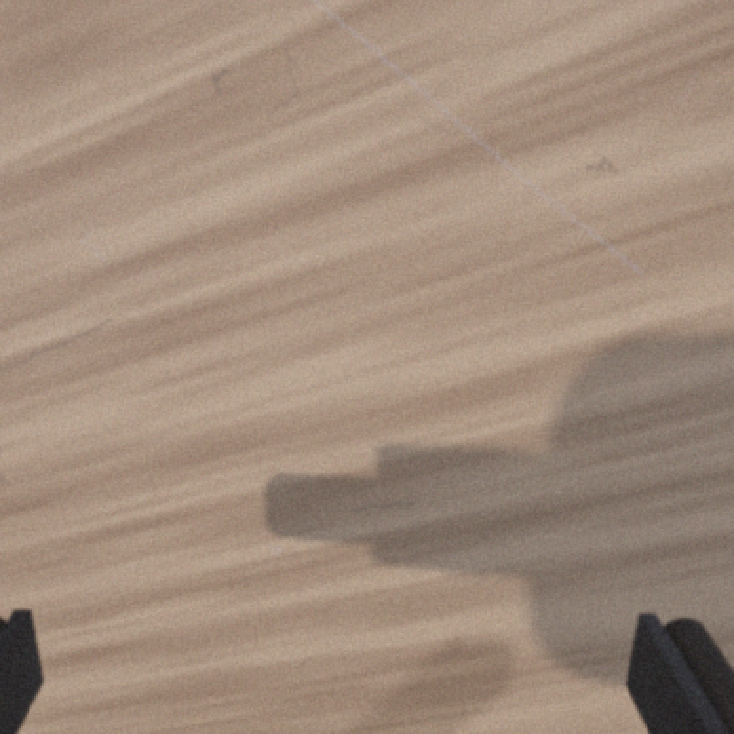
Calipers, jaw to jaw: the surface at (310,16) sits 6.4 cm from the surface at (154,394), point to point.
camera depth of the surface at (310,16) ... 11.2 cm
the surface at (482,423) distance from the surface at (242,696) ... 7.4 cm
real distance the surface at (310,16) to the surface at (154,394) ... 6.4 cm
